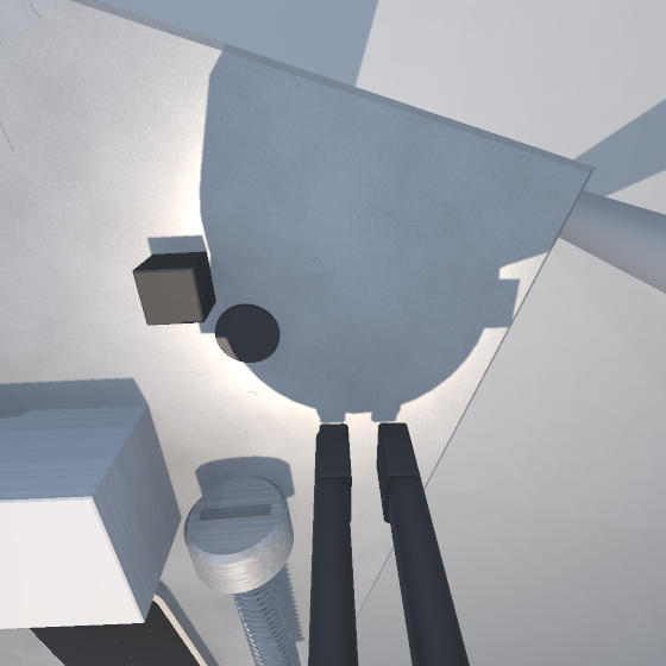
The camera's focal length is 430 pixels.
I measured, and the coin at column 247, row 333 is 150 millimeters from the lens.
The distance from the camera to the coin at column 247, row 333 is 150 millimeters.
